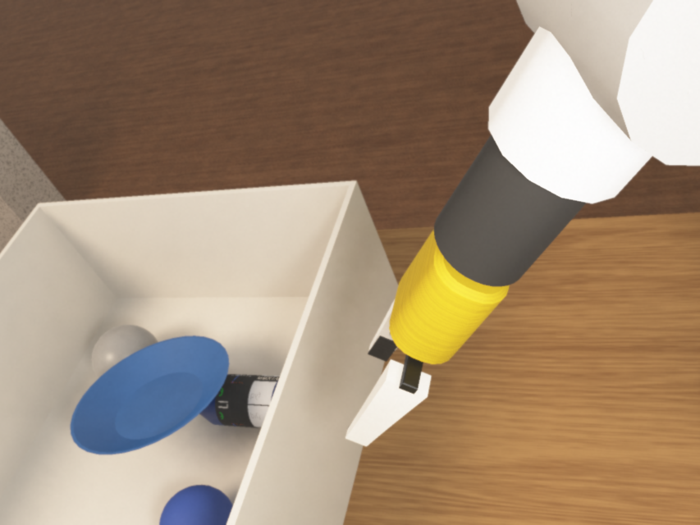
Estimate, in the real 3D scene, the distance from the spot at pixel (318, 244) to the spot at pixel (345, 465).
Roughly 234 millimetres in a straight line.
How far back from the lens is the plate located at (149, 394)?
The depth is 714 millimetres.
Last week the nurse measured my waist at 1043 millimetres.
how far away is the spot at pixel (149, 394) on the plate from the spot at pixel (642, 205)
Approximately 1566 millimetres.
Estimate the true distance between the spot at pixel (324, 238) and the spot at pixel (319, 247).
17 millimetres or so.
